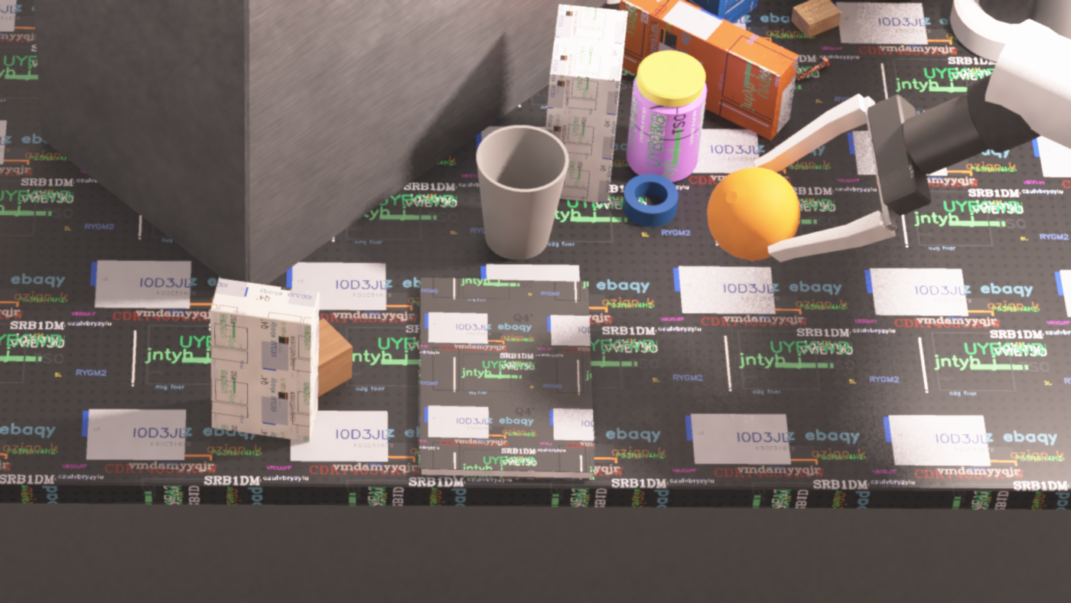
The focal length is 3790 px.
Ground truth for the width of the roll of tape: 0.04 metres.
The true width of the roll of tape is 0.04 metres.
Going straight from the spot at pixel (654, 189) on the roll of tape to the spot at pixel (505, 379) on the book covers 0.22 metres.
